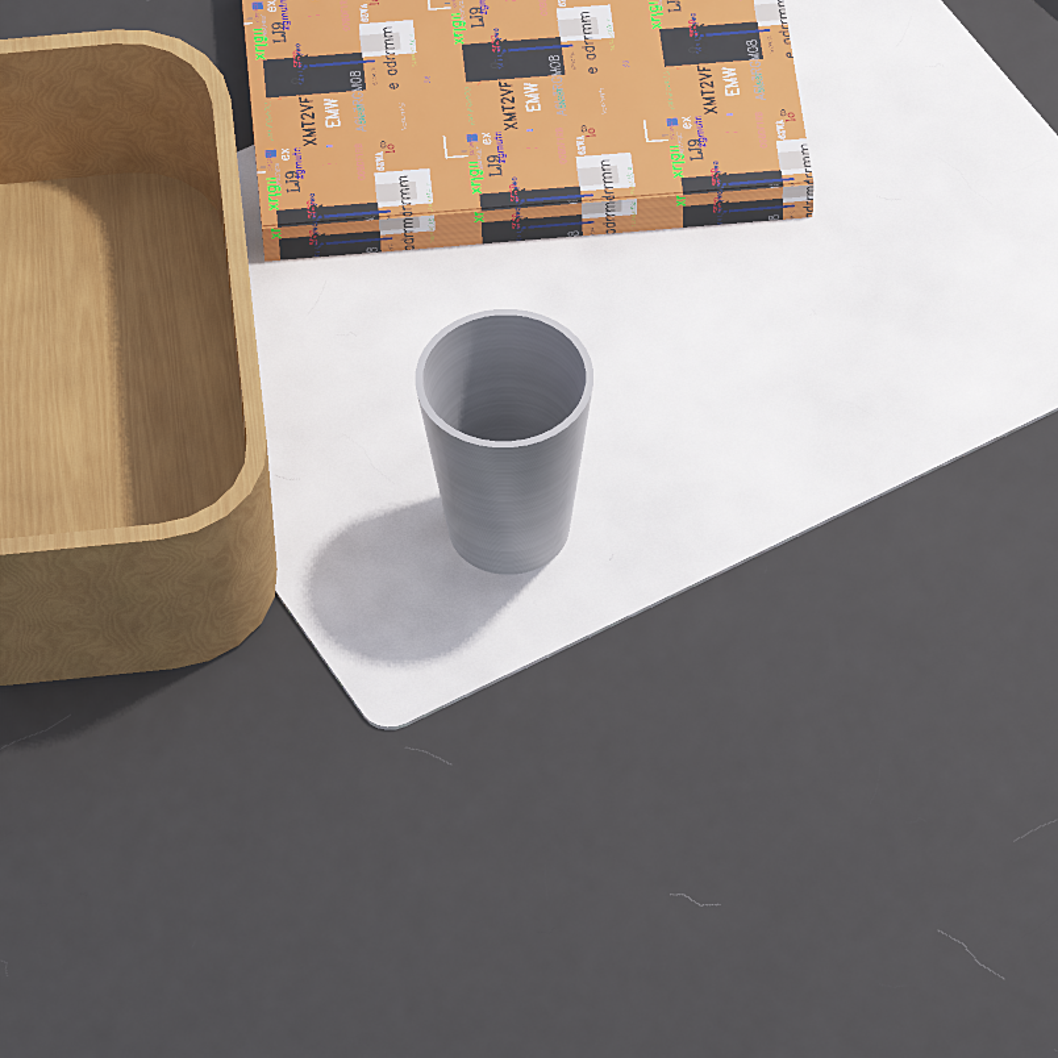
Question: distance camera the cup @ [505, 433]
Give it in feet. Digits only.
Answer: 7.8

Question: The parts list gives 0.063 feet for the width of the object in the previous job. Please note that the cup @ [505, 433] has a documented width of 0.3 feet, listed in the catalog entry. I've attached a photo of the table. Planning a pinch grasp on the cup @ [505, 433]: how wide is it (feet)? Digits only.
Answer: 0.3

